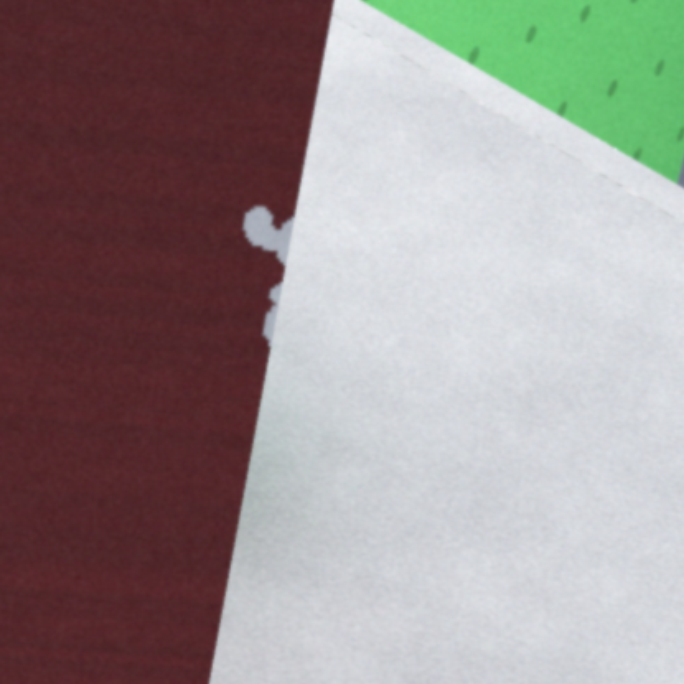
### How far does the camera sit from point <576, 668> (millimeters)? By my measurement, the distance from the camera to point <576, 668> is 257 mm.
257 mm

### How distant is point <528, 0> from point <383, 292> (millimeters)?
roughly 674 mm

